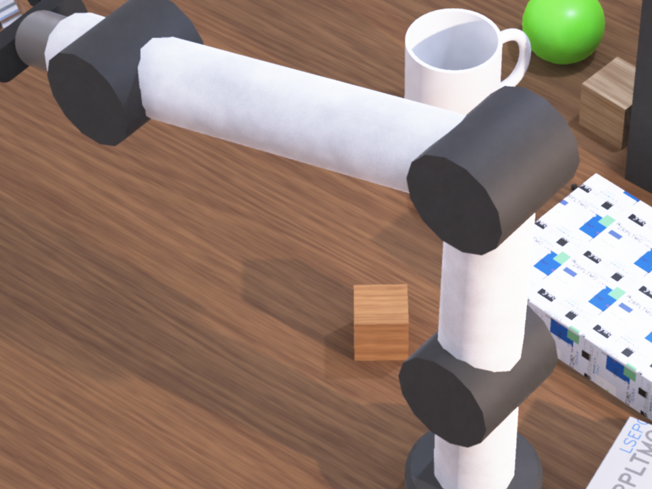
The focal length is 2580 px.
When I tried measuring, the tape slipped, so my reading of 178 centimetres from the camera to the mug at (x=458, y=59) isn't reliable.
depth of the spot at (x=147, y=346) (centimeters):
206
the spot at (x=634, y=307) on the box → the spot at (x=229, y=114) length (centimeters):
42
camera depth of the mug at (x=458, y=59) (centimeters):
223
